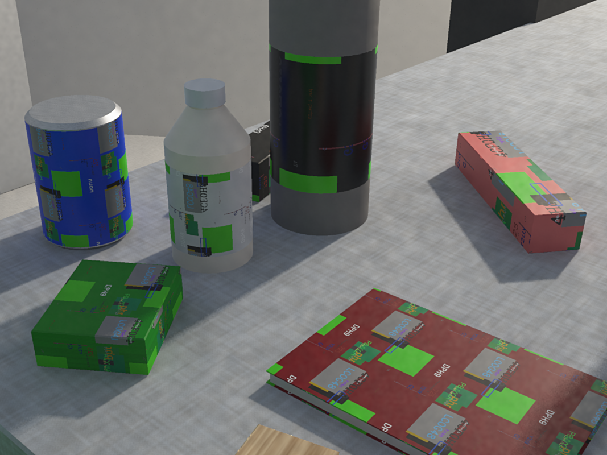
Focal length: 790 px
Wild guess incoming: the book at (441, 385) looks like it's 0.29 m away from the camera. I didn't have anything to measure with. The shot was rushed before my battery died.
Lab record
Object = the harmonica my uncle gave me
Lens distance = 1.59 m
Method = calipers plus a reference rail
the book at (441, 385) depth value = 0.485 m.
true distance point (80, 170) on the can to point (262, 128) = 0.225 m.
